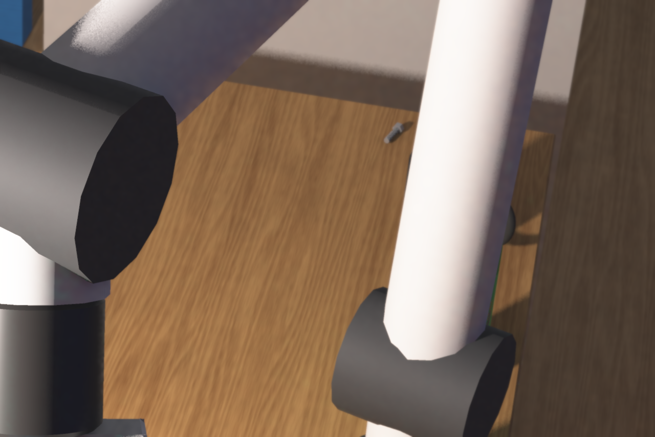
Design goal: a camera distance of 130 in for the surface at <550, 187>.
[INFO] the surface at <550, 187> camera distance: 98 in
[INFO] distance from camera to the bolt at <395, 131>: 83.2 in
